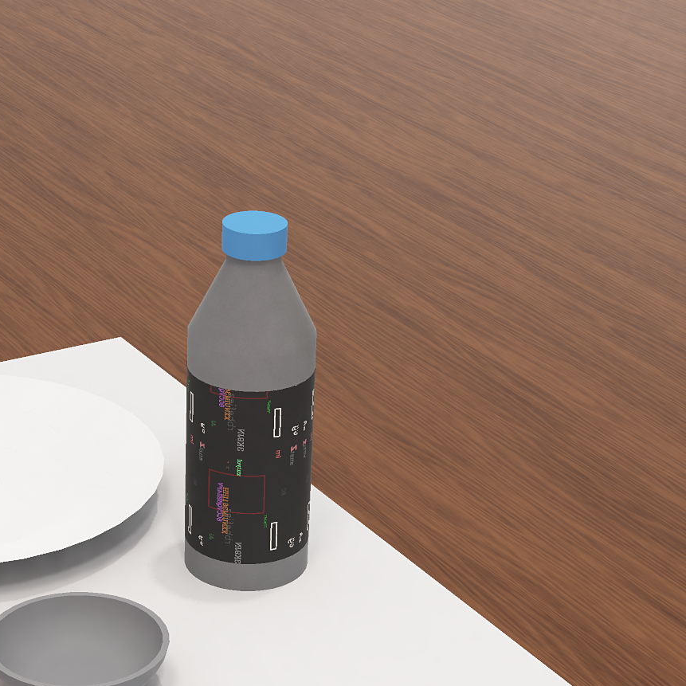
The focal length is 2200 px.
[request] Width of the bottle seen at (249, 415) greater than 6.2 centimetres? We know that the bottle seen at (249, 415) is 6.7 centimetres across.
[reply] Yes.
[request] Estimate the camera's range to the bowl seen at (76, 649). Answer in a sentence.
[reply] The camera is 112.1 centimetres from the bowl seen at (76, 649).
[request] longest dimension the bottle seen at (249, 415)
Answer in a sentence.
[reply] It's 20.6 centimetres long.
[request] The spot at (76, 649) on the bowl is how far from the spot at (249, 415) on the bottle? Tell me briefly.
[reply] 15 centimetres
